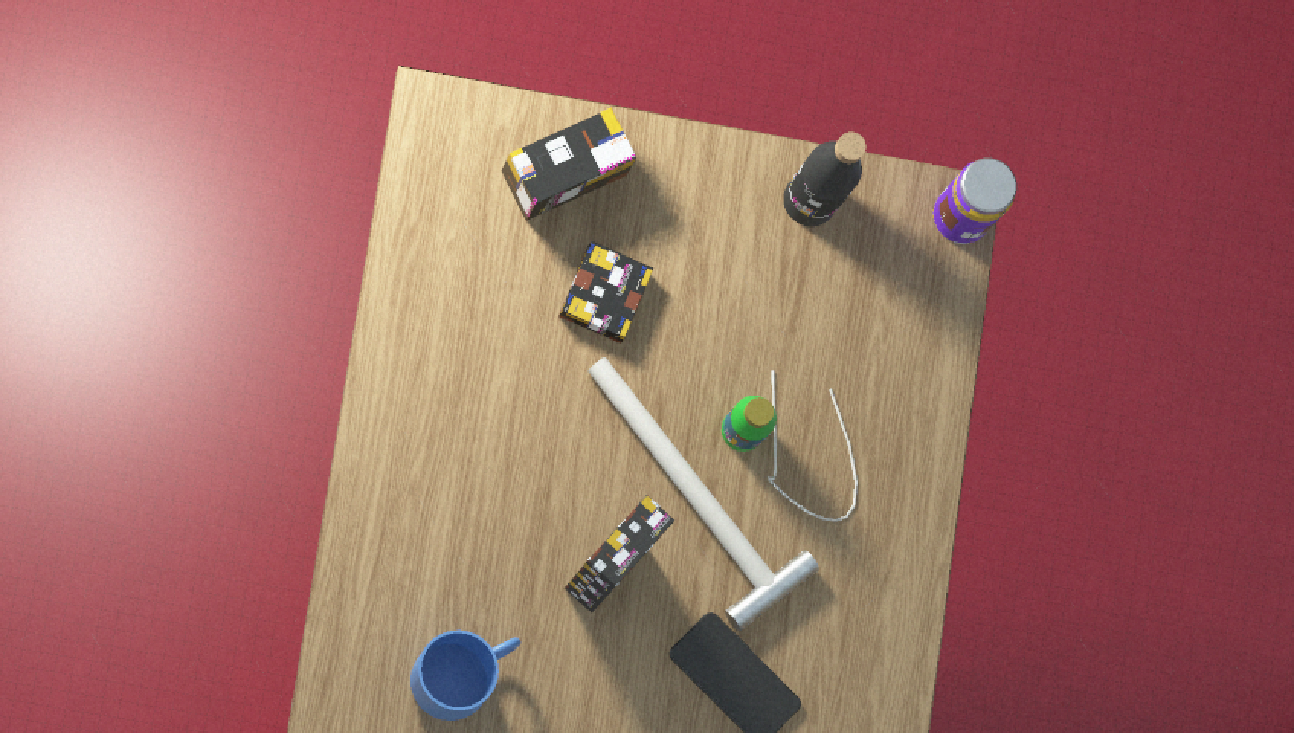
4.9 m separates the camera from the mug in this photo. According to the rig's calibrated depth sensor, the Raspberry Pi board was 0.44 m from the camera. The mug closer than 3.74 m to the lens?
Nope
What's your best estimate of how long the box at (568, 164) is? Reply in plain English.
It's 0.14 m long.
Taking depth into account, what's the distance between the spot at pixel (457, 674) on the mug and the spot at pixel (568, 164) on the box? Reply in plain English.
It comes to 0.56 m.
